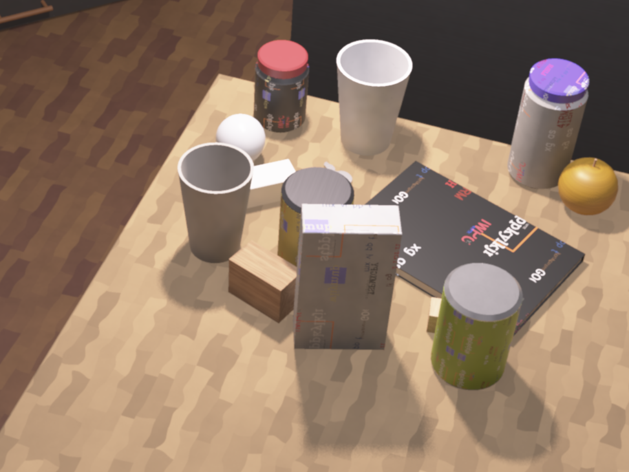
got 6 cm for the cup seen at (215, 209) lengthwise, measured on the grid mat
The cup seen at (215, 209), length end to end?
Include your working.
True size: about 6.0 cm, as given
No estimate is needed, so the answer is 6.0 cm.
